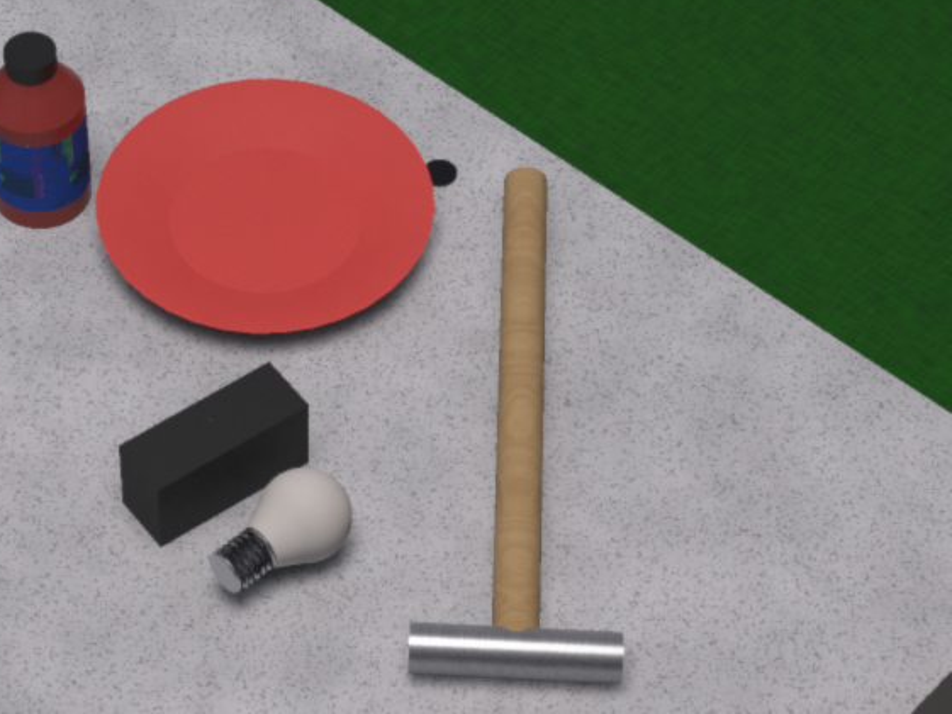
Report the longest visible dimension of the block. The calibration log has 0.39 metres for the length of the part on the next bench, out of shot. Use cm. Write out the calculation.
Depth ≈ 187.2 cm
Endpoints: (126, 504), (304, 402)
Size in pixels = √((304 − 126)² + (504 − 402)²) = 205 px
Focal length ≈ 3490 px
Actual size = depth × size in pixels ÷ focal length = 187.2 × 205 ÷ 3490 = 11.0 cm
